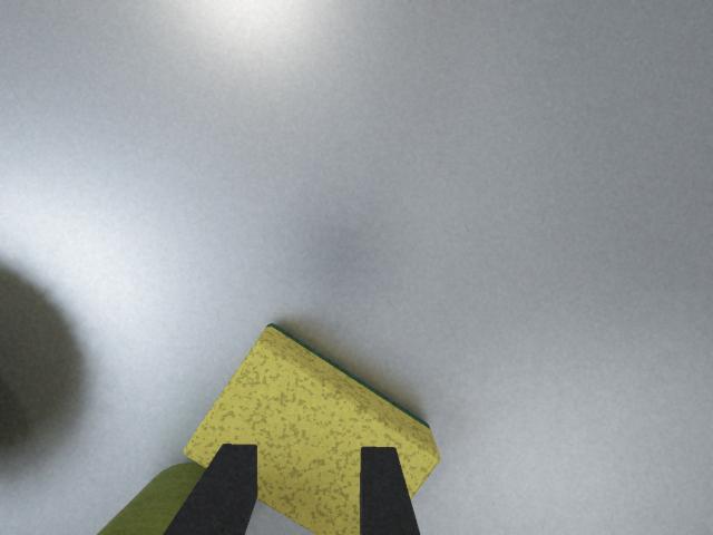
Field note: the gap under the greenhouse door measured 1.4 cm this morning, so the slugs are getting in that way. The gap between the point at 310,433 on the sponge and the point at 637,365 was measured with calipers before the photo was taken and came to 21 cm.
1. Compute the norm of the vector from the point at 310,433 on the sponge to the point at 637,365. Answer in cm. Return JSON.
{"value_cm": 21}
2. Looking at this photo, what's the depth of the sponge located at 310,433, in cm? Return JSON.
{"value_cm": 26}
